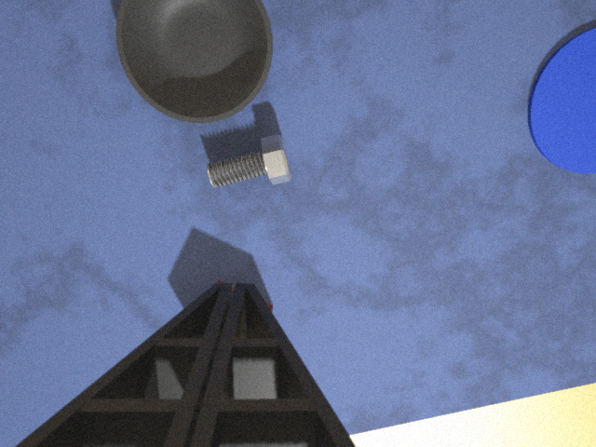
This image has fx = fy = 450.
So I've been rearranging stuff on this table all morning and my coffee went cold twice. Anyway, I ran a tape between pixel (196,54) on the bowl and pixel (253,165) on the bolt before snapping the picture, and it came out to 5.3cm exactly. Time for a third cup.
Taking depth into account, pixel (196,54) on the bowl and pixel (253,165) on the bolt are 5.3cm apart.
